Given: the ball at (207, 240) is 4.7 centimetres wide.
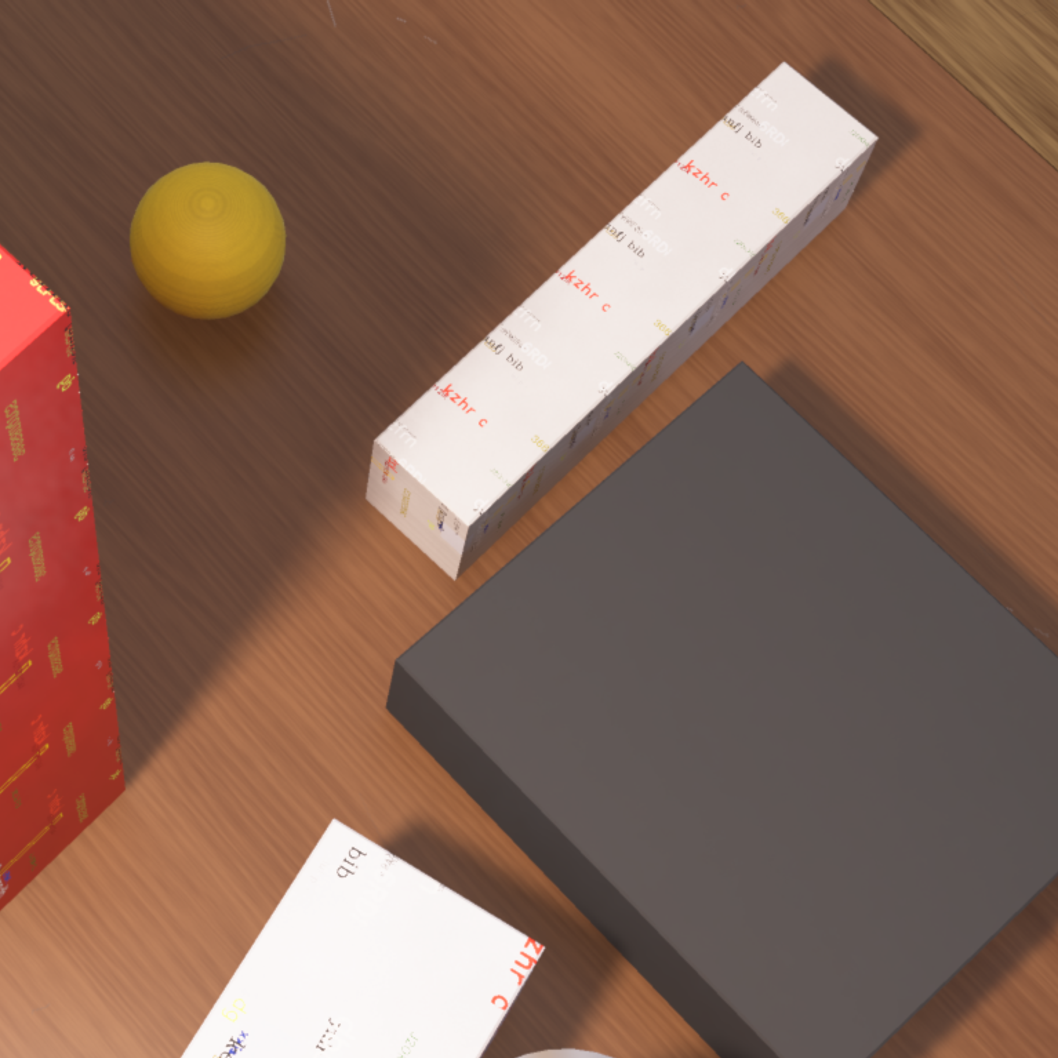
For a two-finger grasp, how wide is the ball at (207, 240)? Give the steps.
True size = 4.7 cm (as stated)
No estimate is needed, so the answer is 4.7 cm.
